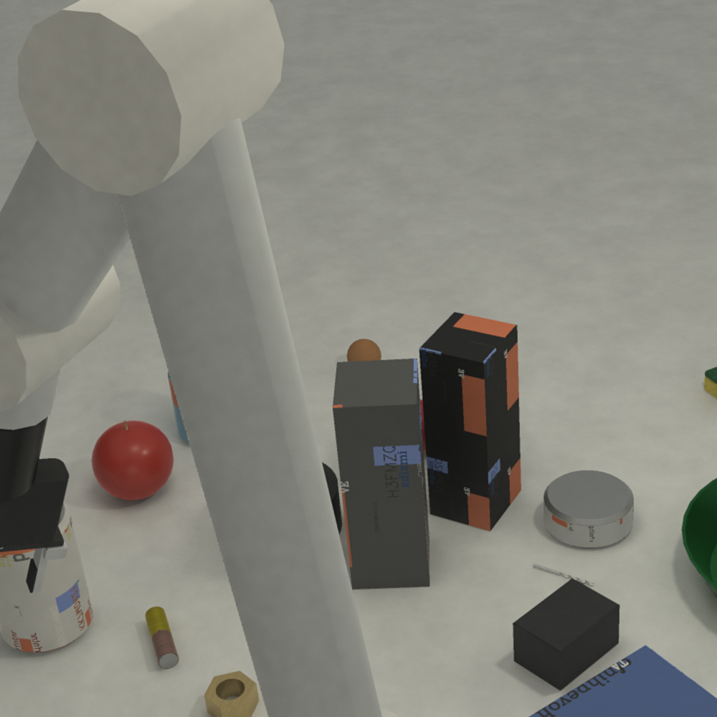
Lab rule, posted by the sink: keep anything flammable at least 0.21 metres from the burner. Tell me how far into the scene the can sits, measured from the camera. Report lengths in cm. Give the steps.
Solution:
Actual size ≈ 8.3 cm
Opposite edges: (543, 509), (633, 509)
Size in pixels = 633 - 543 = 90 px
Focal length ≈ 1380 px
Distance from the camera = focal length * actual size / size in pixels = 1380 * 8.3 / 90 = 127.3 cm
